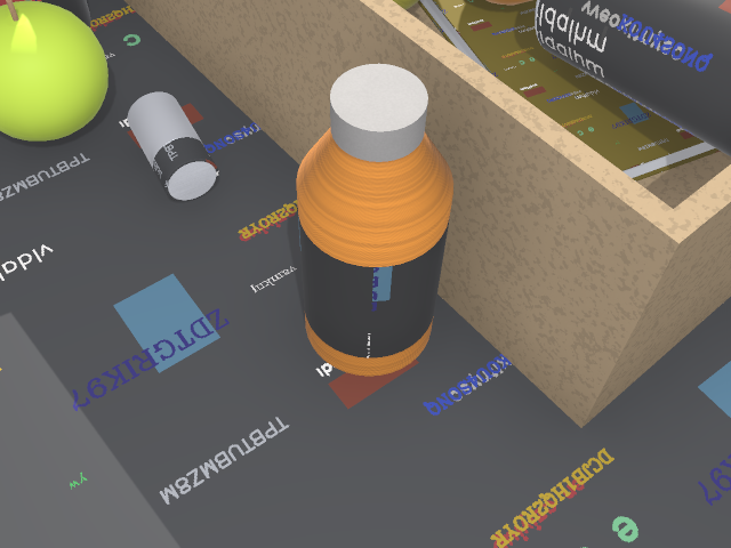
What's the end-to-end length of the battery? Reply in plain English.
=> Probably 5.5 centimeters.
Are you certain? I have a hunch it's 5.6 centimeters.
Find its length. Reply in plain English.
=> Probably 5.5 centimeters.
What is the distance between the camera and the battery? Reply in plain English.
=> Depth: 38.5 centimeters.
